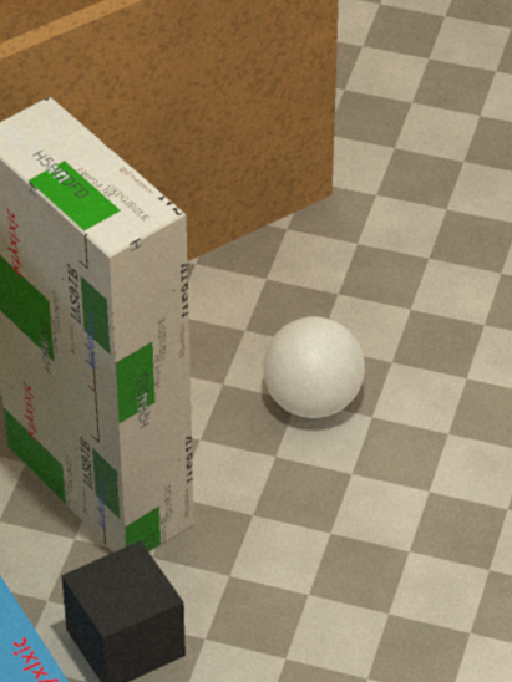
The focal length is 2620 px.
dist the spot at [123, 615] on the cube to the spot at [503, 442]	0.21 m
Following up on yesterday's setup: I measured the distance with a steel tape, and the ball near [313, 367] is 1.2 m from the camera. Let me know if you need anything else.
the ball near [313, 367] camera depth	1.2 m
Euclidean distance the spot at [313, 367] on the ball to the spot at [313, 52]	0.16 m
